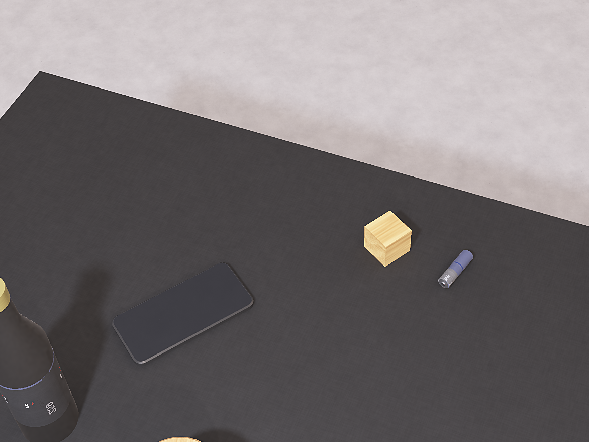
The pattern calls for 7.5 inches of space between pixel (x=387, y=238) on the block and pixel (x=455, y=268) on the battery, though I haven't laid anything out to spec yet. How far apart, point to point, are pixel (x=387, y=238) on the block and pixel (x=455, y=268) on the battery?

The Euclidean distance from pixel (x=387, y=238) on the block to pixel (x=455, y=268) on the battery measures 3.2 inches.

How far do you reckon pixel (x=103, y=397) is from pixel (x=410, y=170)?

Measured point to point, pixel (x=103, y=397) and pixel (x=410, y=170) are 60 inches apart.

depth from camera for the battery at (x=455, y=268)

The battery at (x=455, y=268) has a depth from the camera of 44.1 inches.

